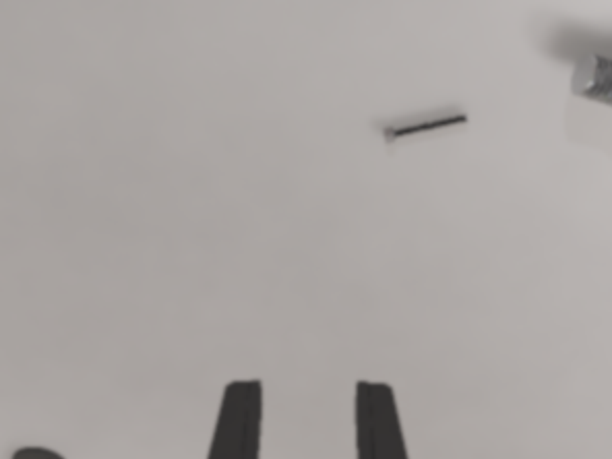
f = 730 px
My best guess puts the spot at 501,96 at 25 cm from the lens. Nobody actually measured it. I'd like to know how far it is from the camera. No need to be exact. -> Approximately 22 cm.
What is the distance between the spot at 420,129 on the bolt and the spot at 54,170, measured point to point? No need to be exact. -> That's roughly 12 cm.
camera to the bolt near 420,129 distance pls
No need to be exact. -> Around 22 cm.
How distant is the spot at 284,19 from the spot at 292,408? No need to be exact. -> Just about 19 cm.
